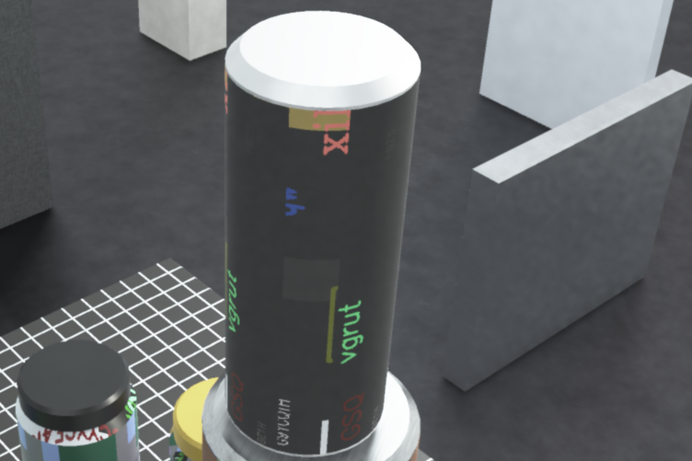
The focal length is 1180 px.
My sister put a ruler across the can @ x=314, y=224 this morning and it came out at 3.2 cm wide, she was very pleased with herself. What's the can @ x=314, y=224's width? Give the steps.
Real span ≈ 3.2 cm (your figure)
No estimate is needed, so the answer is 3.2 cm.
